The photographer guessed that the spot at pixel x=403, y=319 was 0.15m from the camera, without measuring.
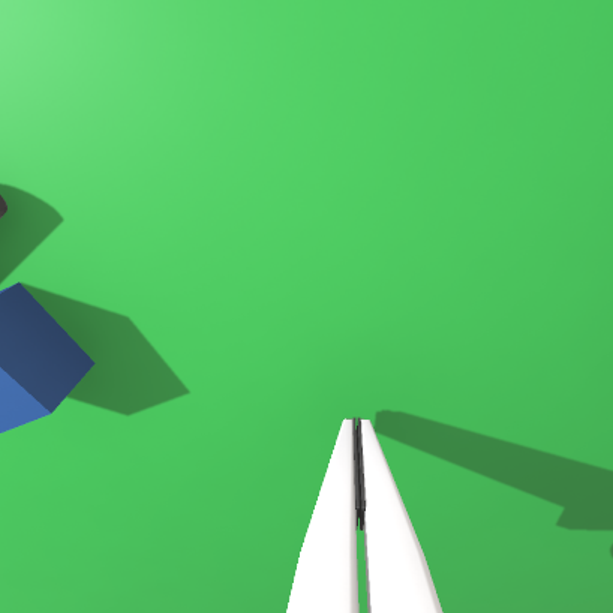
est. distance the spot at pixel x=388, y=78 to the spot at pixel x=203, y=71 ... 0.05m.
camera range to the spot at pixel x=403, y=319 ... 0.13m.
